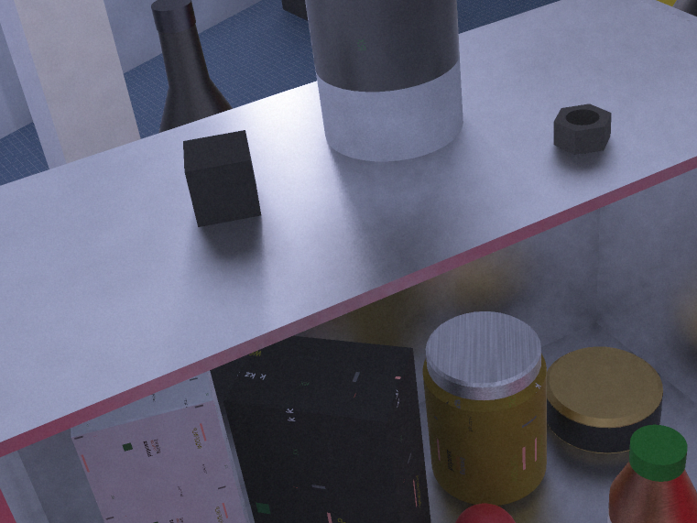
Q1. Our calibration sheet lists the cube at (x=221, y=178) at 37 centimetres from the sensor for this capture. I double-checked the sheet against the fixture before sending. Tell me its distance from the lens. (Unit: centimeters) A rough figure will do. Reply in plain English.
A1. In camera coordinates, the cube at (x=221, y=178) has a depth of 37 centimetres.

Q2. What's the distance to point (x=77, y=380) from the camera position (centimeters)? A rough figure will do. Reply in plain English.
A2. The scene depth at point (x=77, y=380) is 32 centimetres.

